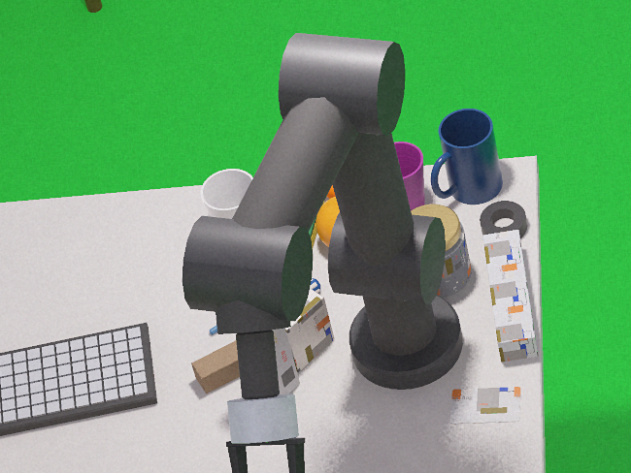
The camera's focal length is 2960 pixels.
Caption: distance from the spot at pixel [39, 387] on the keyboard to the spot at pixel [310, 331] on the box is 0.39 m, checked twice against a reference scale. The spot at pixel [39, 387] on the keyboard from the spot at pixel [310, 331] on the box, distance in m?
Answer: 0.39 m
